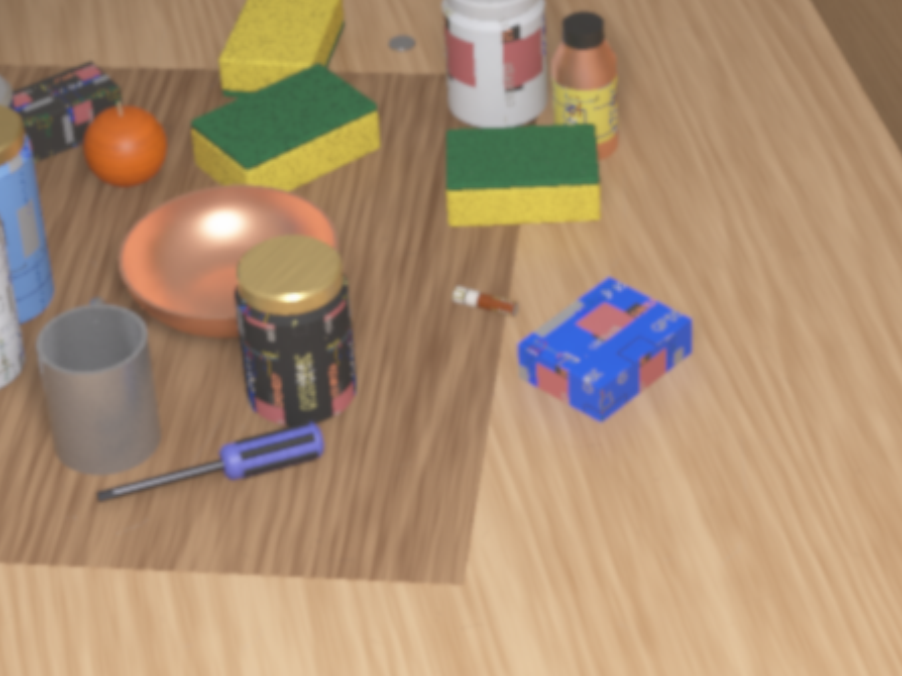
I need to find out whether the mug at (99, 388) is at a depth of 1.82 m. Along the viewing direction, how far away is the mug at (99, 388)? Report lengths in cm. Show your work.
True span ≈ 6.7 cm
Edge pixels: (44, 395), (152, 377)
Span in the image = √((152 − 44)² + (395 − 377)²) = 109 px
Focal length ≈ 2890 px
Distance from the camera = focal length × true span ÷ span in the image = 2890 × 6.7 ÷ 109 = 177.6 cm
